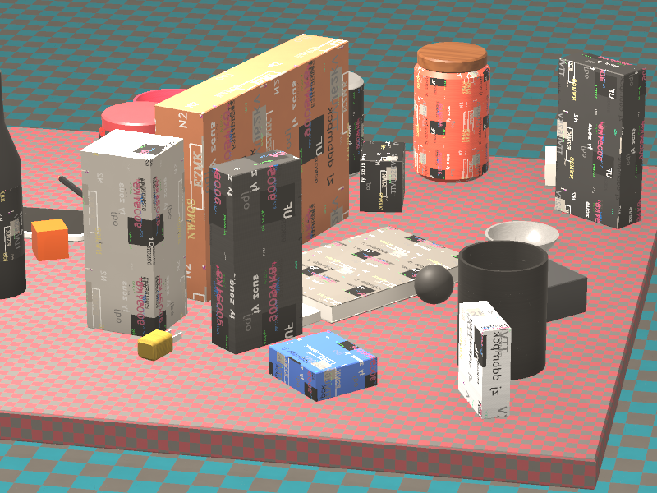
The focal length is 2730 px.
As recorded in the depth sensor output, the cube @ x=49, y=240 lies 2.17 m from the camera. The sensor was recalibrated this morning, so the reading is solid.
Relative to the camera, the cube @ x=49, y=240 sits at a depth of 2.17 m.
